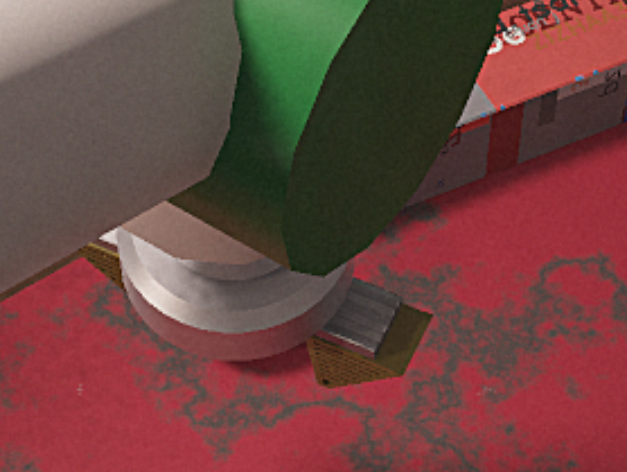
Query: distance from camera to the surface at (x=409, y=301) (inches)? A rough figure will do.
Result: Around 40 in
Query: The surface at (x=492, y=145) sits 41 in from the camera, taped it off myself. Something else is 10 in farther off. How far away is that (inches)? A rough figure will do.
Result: 51 in
